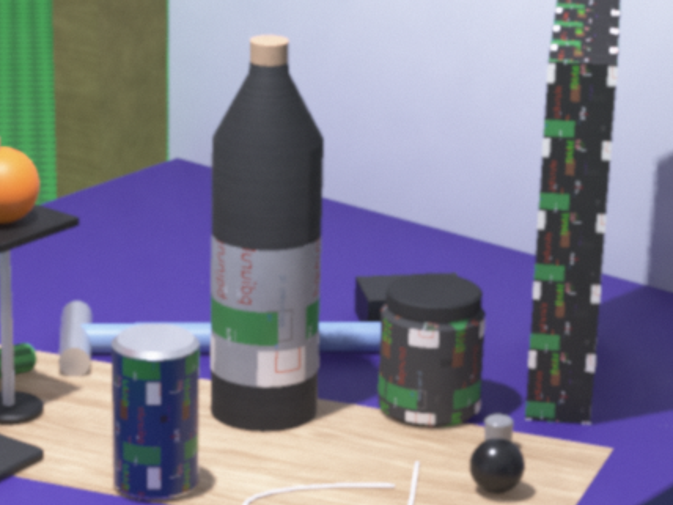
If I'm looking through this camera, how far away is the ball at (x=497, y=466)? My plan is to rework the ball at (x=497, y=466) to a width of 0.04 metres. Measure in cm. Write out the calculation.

Physical size: about 4.2 cm
Edges: (469, 465), (524, 465)
Apparent size = 524 - 469 = 55 px
Focal length: about 2460 px
Depth = focal length * physical size / apparent size = 2460 * 4.2 / 55 = 187.9 cm
